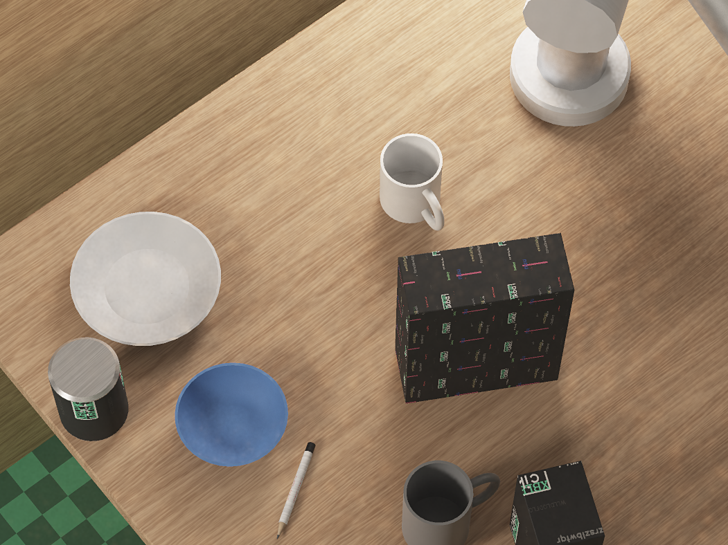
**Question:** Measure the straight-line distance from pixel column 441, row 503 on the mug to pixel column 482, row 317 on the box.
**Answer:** 0.23 meters.

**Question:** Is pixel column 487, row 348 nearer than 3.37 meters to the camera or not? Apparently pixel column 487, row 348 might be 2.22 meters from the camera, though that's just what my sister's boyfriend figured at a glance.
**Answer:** Yes.

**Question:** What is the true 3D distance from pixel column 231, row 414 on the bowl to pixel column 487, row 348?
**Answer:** 0.29 meters.

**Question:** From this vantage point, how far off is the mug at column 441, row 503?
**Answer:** 2.41 meters.

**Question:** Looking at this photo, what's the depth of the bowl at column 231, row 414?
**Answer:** 2.46 meters.

